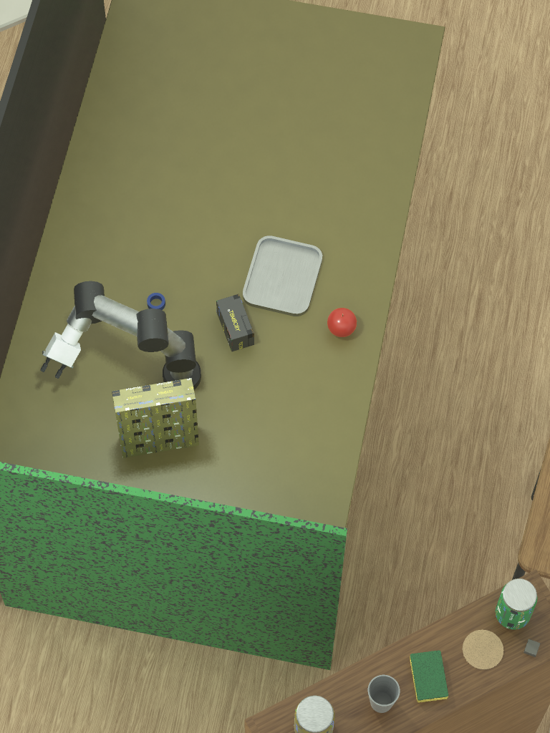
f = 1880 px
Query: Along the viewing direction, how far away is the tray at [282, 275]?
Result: About 5.02 m
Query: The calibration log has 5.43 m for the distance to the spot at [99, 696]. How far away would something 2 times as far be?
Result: 10.86 m
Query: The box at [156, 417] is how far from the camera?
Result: About 4.6 m
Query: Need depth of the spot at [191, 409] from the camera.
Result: About 4.6 m
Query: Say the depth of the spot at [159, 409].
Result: About 4.56 m
